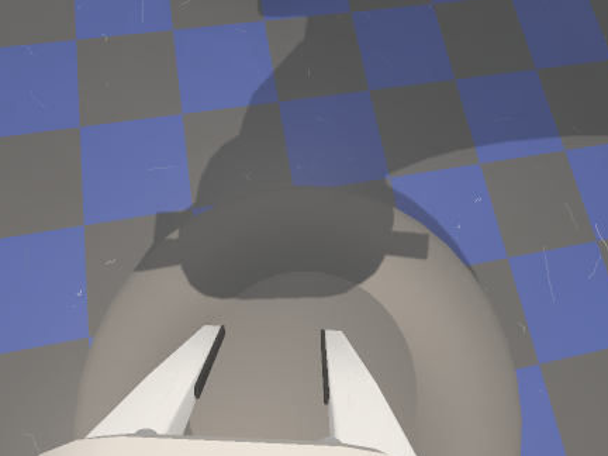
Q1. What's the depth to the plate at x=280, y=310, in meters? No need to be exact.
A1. 0.15

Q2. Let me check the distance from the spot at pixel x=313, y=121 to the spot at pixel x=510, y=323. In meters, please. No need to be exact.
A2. 0.14

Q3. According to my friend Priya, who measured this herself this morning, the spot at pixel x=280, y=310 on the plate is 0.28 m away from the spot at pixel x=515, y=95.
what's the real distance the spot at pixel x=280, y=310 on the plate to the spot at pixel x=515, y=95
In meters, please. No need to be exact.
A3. 0.28

